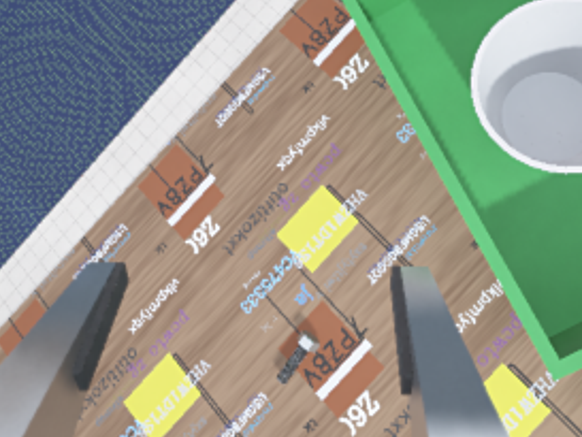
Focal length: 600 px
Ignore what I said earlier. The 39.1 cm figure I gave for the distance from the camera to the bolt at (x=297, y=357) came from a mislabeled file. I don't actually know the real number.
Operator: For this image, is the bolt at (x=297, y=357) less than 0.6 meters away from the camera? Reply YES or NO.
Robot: YES
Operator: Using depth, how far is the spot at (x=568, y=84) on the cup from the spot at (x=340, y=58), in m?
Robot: 0.15 meters
